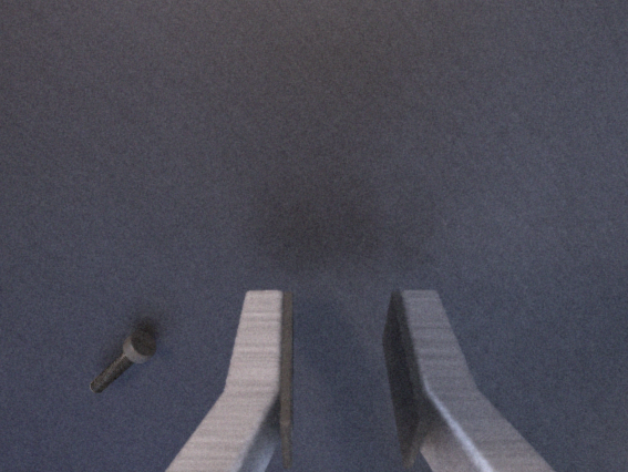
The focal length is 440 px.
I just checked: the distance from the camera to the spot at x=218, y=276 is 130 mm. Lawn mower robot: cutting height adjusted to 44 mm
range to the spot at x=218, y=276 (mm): 130
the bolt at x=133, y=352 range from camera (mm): 134
